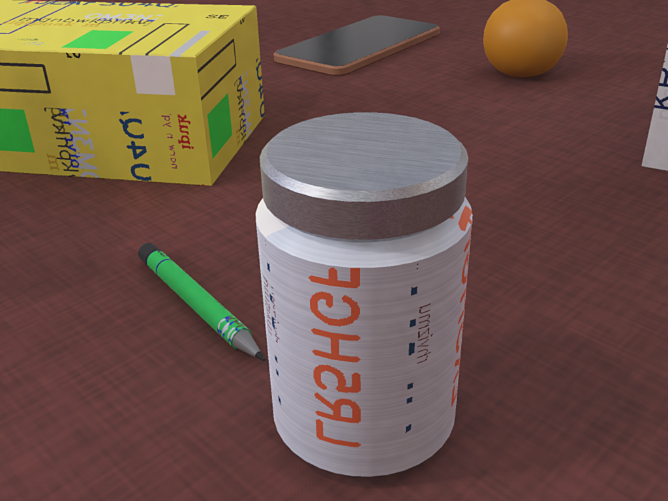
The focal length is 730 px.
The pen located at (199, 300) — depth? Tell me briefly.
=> Estimated at 30.9 cm.
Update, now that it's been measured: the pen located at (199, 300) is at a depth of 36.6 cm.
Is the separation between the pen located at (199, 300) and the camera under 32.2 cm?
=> nope
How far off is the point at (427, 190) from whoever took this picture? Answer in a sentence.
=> That's 21.9 cm.
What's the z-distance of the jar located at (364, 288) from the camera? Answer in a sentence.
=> The camera is 22.7 cm from the jar located at (364, 288).
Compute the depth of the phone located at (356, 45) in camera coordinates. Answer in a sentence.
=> The depth is 75.1 cm.
